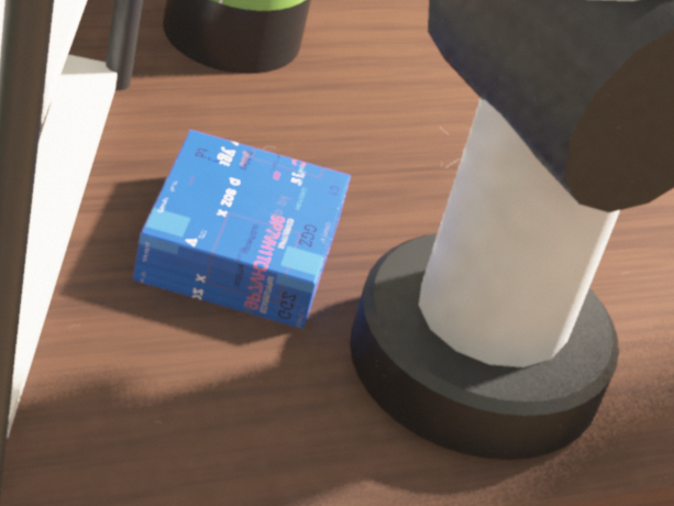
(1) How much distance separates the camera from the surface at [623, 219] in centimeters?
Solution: about 84.8 centimetres
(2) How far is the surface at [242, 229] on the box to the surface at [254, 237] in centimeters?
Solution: about 0.7 centimetres
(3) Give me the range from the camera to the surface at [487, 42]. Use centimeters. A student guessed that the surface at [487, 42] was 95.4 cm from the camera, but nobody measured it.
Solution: about 61.2 centimetres
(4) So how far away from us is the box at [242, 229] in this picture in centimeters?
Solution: about 73.6 centimetres
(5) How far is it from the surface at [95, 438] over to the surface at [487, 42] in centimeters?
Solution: about 22.1 centimetres
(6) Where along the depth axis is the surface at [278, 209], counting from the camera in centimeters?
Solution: about 75.2 centimetres
